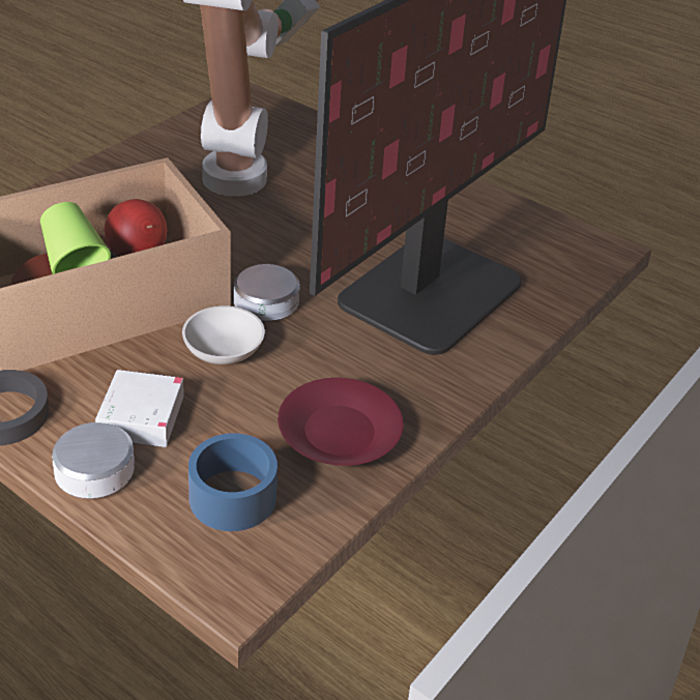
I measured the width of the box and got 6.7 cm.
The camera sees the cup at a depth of 110.5 cm.
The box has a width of 6.7 cm.
